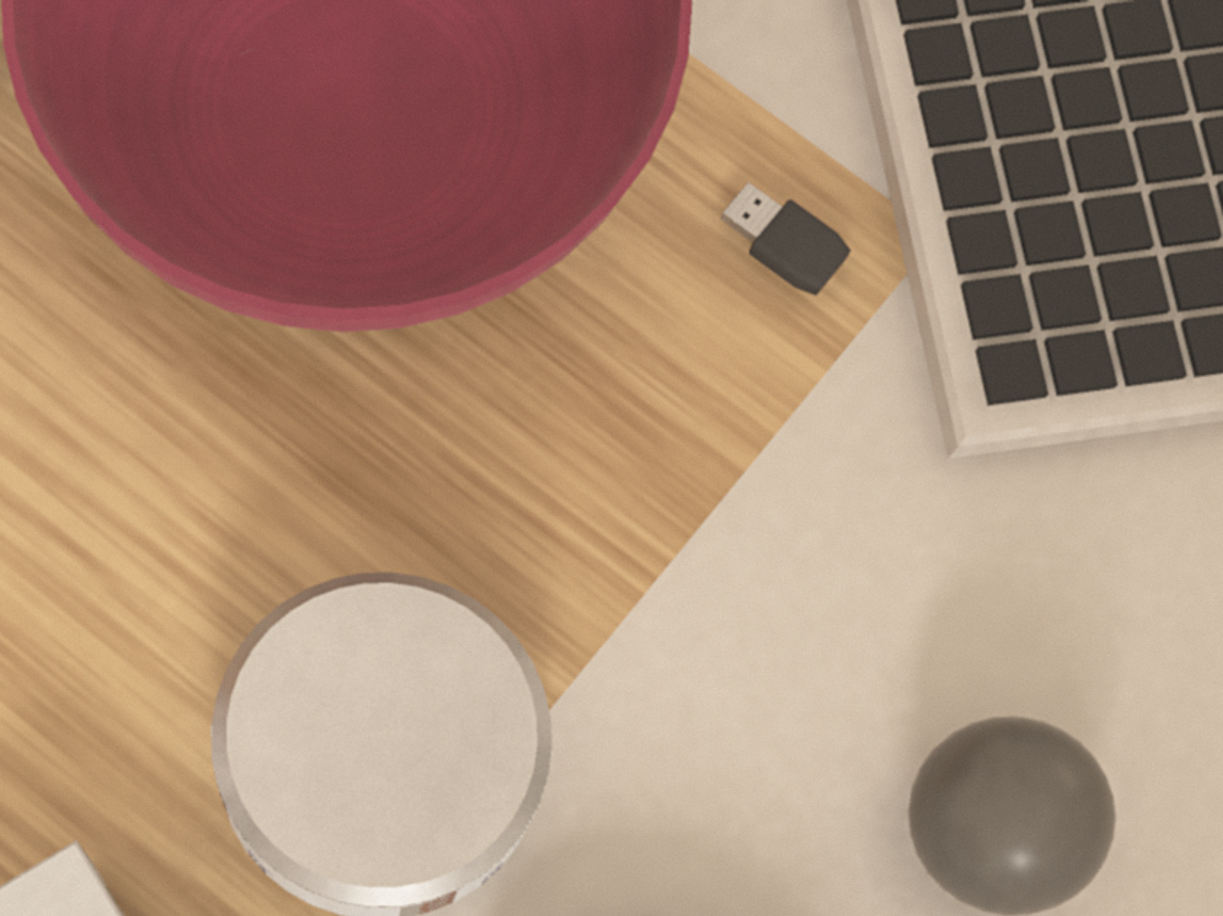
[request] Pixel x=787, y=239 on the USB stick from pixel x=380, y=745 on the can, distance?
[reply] about 0.187 metres
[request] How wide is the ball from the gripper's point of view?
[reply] about 0.049 metres
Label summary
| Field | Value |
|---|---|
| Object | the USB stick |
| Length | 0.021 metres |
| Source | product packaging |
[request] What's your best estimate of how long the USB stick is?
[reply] 0.021 metres
